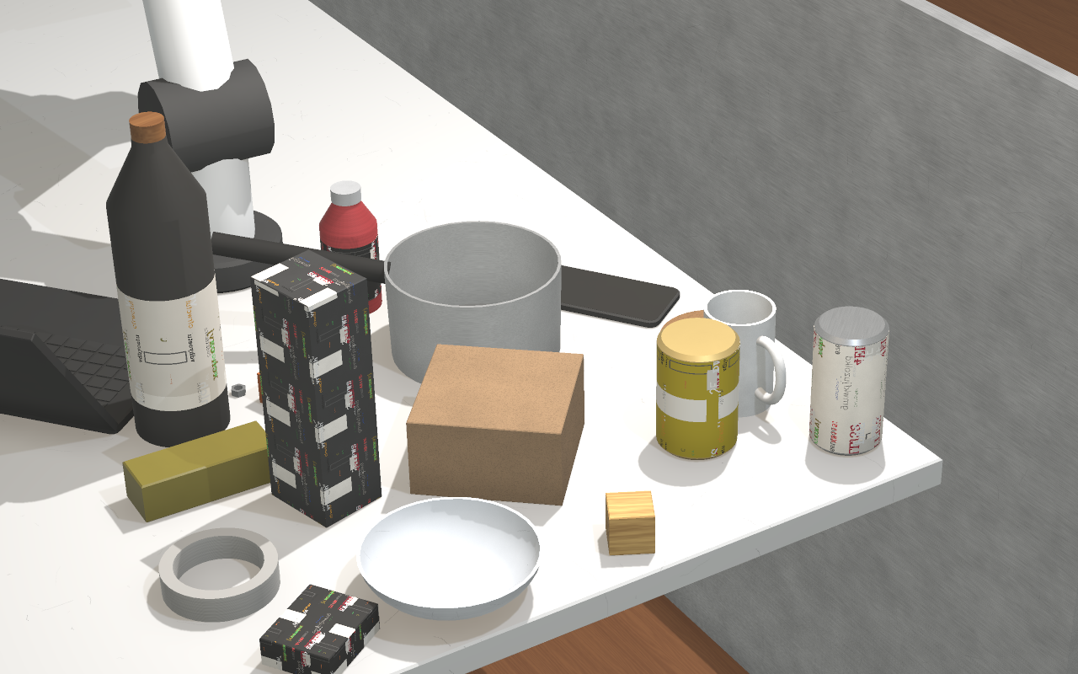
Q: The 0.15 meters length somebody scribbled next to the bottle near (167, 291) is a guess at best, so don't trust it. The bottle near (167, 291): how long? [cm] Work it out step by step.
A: Distance from the camera ≈ 202.7 cm
Endpoints: (144, 112), (188, 441)
Size in pixels = √((188 - 144)² + (441 - 112)²) = 332 px
Focal length ≈ 2280 px
Physical size = distance from the camera × size in pixels / focal length = 202.7 × 332 / 2280 = 29.5 cm
